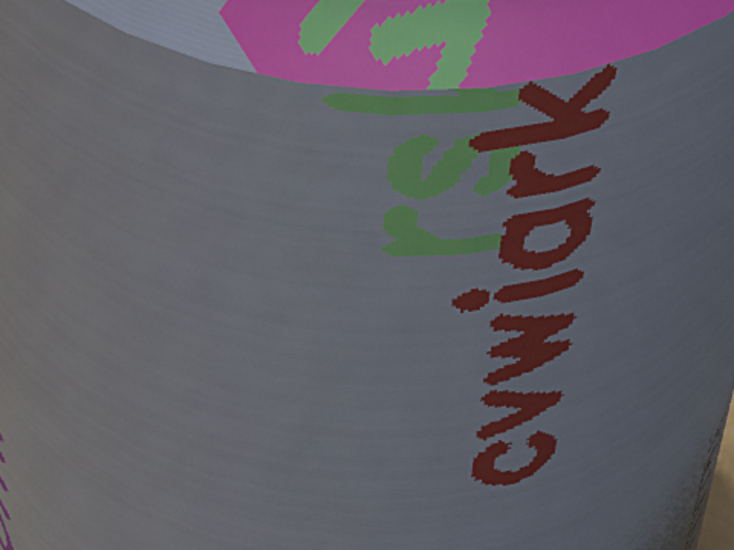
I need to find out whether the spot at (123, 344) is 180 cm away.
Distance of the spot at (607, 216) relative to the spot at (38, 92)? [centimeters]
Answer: 4.7 cm
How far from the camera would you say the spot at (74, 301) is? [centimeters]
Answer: 23.4 cm
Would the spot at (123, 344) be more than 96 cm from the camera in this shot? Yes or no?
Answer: No
